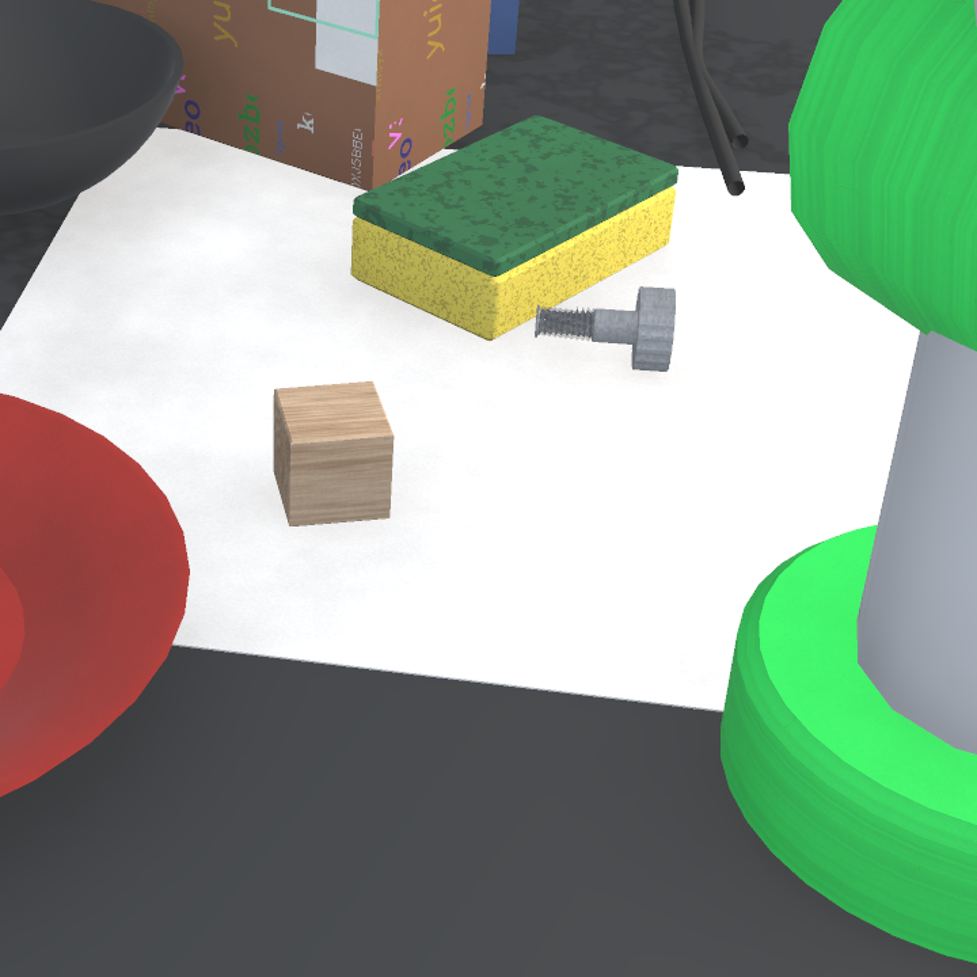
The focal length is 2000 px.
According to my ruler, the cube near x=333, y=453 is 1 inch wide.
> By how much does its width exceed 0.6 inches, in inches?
0.4 inches
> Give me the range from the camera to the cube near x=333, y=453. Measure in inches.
16.3 inches
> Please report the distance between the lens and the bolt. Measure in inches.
18.4 inches
